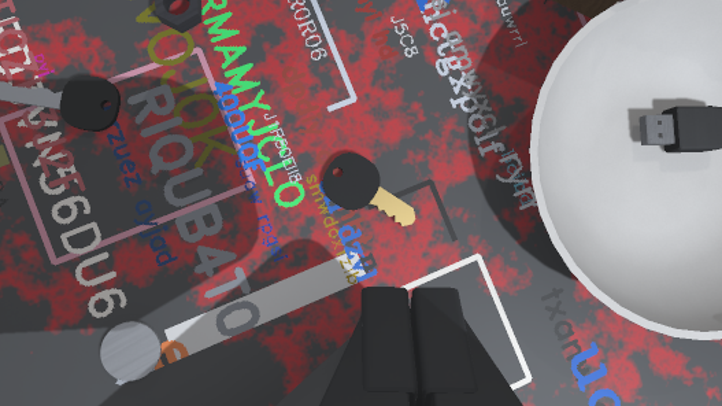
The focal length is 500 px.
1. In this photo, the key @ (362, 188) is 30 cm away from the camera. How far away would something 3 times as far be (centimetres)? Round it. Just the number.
90
